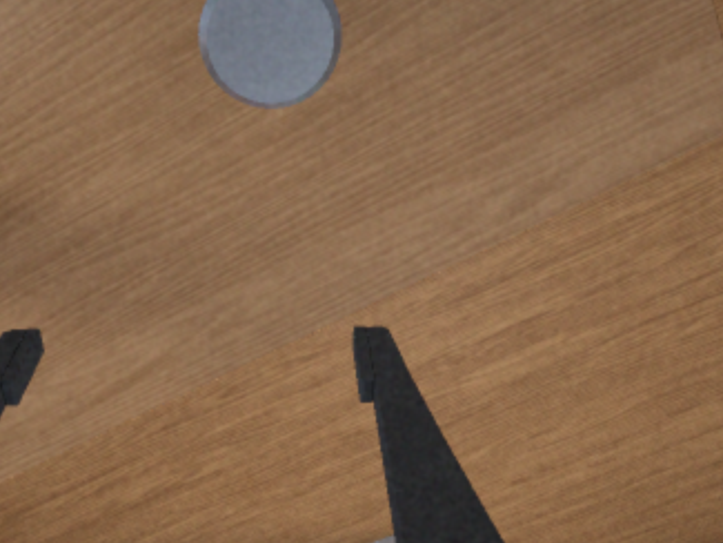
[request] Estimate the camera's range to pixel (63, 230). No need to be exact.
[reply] About 0.5 m
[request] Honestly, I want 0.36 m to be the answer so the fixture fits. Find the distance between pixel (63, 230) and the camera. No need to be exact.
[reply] About 0.5 m
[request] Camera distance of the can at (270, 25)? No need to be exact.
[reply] About 0.33 m
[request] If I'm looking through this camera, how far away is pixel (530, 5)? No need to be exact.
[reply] About 0.46 m
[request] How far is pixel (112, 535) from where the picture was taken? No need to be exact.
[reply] About 1.74 m
